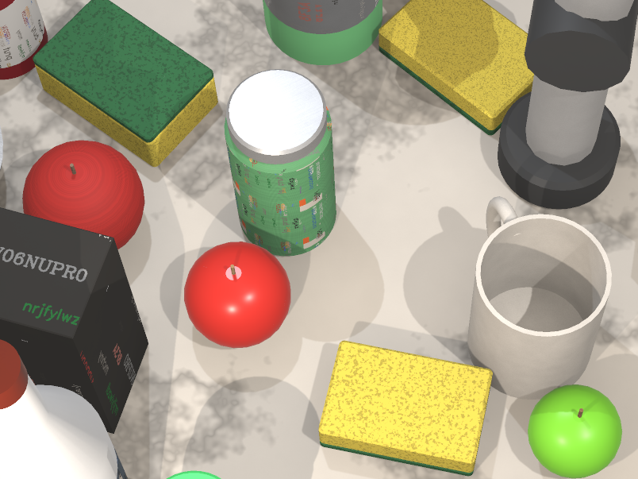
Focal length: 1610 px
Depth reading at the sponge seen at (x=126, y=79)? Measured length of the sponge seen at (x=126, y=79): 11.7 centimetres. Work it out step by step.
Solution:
Physical span: about 11.7 cm (from the question)
Edges: (59, 31), (194, 126)
Span in the image = sqrt((194 - 59)^2 + (126 - 31)^2) = 165 px
Depth = focal length * physical span / span in the image = 1610 * 11.7 / 165 = 114.2 cm
